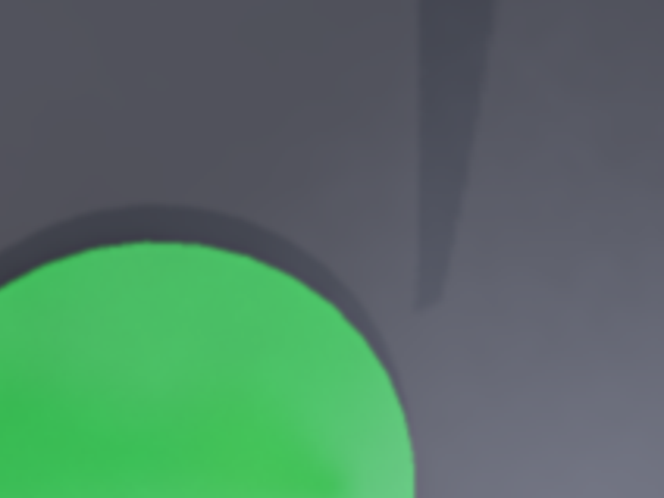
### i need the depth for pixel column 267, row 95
13.4 cm

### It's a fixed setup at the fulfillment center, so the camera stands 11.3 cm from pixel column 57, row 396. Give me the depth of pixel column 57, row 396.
11.3 cm

